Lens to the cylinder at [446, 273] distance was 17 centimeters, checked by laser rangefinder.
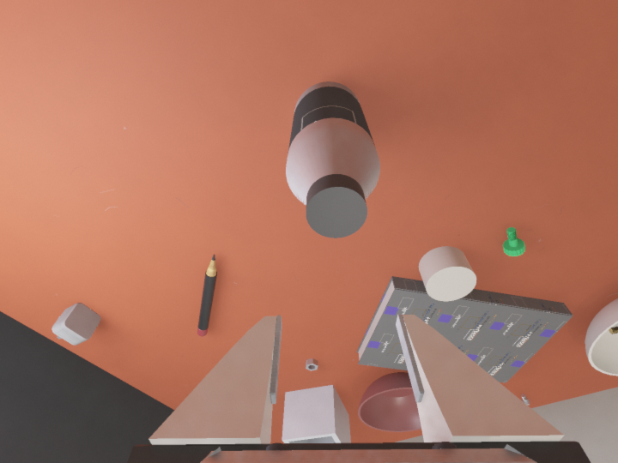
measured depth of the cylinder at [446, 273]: 17 centimeters
